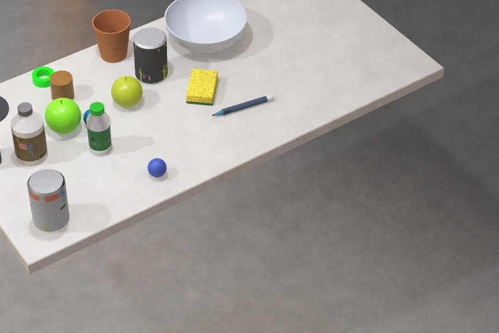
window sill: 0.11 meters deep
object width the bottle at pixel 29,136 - 0.07 meters.
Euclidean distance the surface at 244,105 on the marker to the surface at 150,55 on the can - 0.24 meters.
